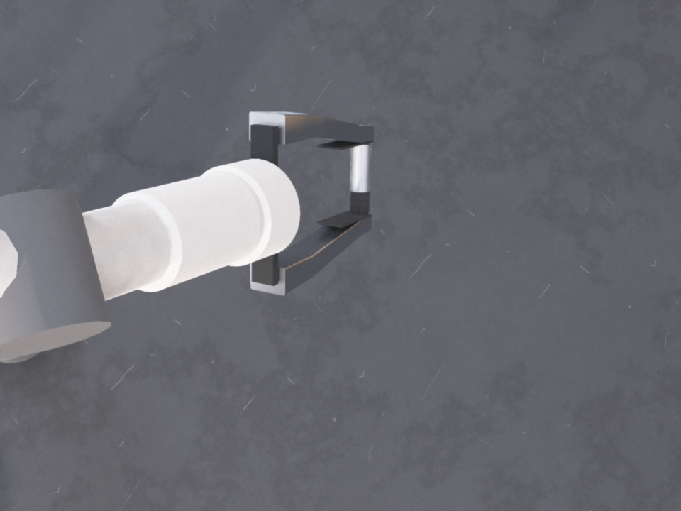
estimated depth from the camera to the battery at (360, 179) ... 0.684 metres.
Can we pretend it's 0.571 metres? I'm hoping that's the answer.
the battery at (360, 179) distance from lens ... 0.684 metres.
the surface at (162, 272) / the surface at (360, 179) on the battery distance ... 0.226 metres.
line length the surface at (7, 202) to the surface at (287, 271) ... 0.217 metres.
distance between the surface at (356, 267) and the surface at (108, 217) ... 0.373 metres.
